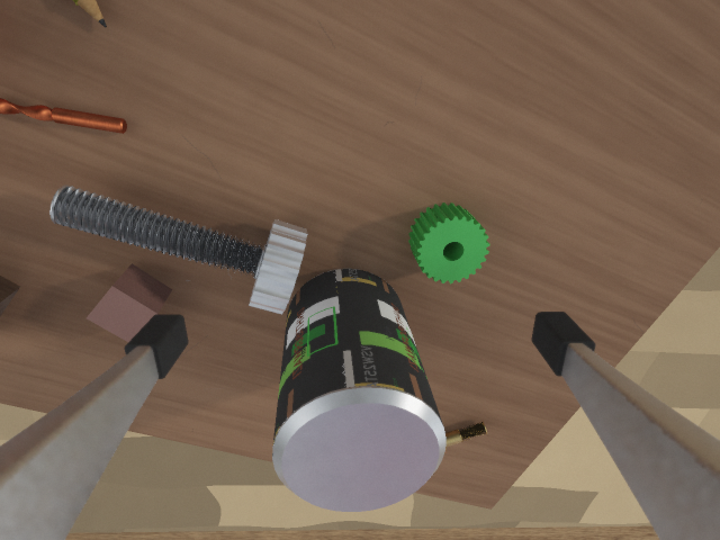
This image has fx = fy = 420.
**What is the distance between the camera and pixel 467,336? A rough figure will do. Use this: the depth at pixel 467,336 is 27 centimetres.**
27 centimetres

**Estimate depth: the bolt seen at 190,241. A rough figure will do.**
19 centimetres

